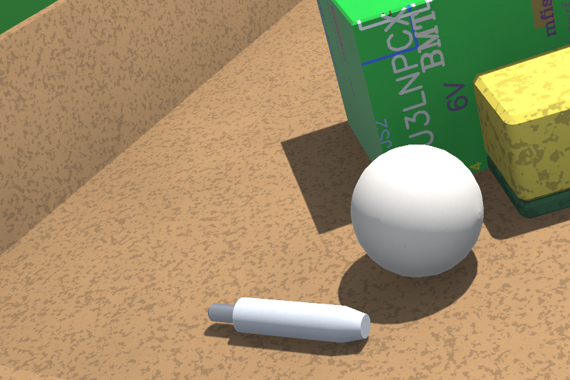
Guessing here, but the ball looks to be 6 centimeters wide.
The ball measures 4 centimeters across.
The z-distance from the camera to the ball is 26 centimeters.
